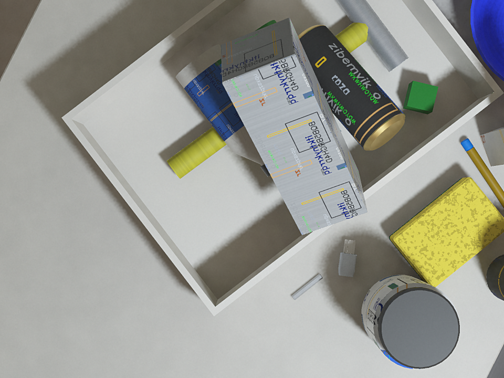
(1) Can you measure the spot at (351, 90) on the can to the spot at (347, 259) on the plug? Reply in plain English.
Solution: Estimated: 20.6 cm.
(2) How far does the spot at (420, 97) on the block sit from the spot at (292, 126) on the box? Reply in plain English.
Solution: Around 21.1 cm, point to point.
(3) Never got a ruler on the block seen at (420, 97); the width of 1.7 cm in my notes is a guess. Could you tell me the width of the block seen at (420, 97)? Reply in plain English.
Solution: Around 3.2 cm, I'd say.
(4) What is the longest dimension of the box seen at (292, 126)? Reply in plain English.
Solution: Approximately 21 cm.
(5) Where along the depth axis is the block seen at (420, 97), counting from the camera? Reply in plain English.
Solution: The block seen at (420, 97) sits about 104 cm away.
